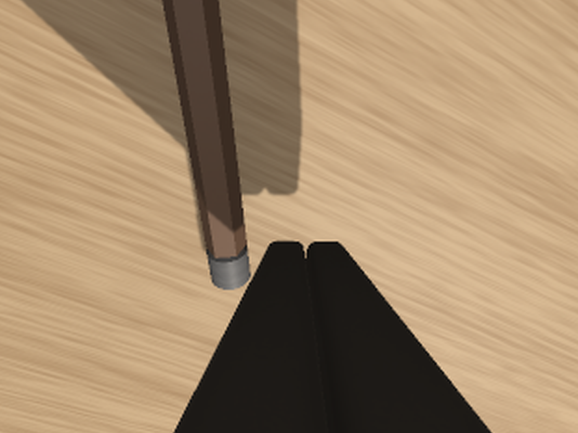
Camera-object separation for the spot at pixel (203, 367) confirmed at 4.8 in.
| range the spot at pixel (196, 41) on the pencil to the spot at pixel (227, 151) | 0.7 in |
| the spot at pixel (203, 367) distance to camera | 4.8 in |
